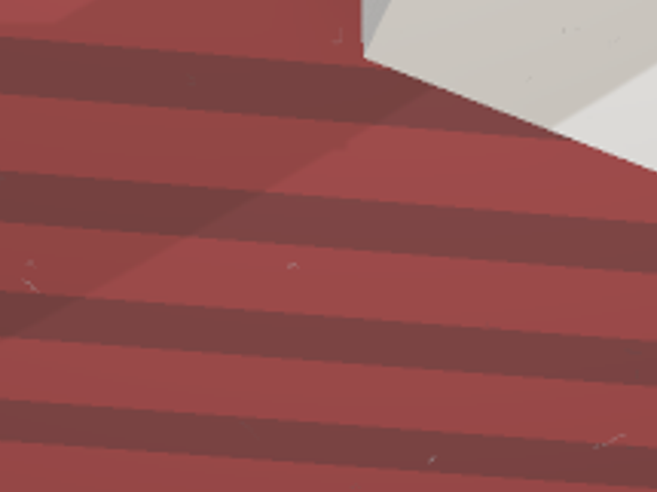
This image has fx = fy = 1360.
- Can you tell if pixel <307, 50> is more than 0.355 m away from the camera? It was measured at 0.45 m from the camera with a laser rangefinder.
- yes
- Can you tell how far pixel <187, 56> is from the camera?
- ~0.452 m
